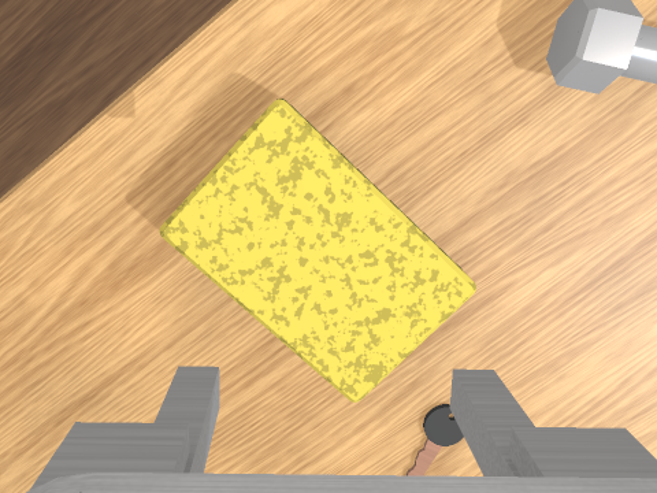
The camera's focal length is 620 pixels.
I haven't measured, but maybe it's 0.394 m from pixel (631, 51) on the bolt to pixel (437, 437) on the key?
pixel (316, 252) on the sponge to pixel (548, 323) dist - 0.117 m
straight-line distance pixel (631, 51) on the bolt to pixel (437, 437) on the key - 0.183 m
